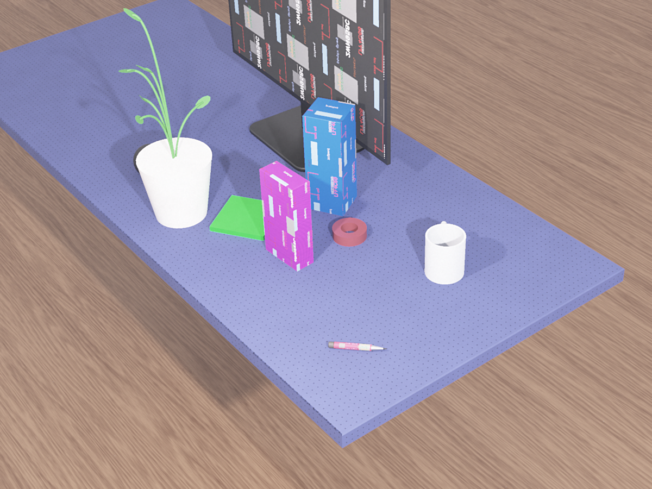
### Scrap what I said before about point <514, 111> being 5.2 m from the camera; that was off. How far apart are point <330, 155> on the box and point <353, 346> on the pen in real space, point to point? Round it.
0.4 m

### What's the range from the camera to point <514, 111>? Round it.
3.9 m

